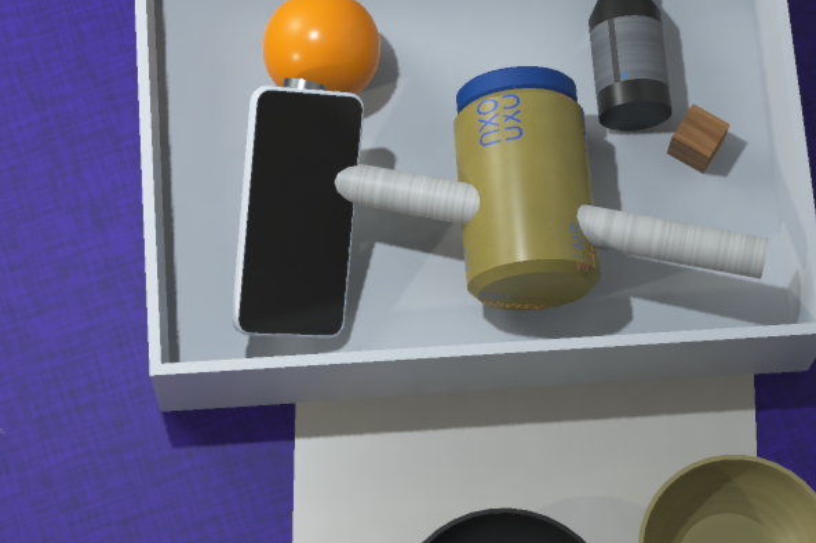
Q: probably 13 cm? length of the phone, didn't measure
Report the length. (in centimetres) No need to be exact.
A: 15
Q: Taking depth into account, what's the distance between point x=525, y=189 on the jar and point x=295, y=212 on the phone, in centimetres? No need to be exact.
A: 14
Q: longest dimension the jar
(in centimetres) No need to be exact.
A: 15
